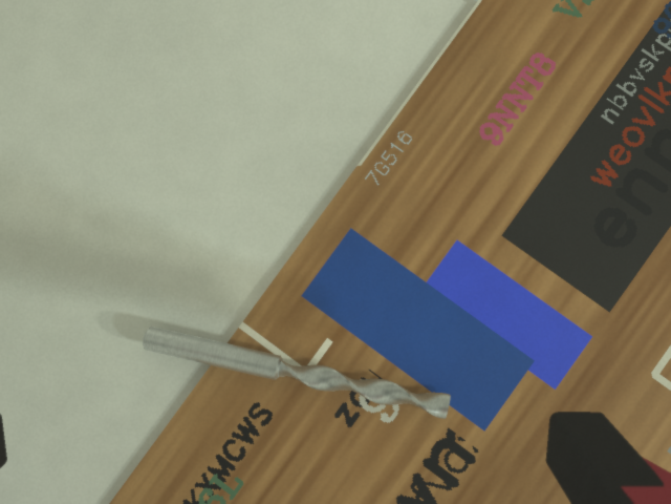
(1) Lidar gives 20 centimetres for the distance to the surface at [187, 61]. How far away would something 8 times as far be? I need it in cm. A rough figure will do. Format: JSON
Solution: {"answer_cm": 160}
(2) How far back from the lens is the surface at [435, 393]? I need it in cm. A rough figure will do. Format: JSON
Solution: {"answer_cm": 19}
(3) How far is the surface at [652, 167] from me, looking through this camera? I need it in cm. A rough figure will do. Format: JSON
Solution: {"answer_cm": 19}
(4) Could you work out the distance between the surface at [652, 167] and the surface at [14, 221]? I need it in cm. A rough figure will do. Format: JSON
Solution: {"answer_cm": 20}
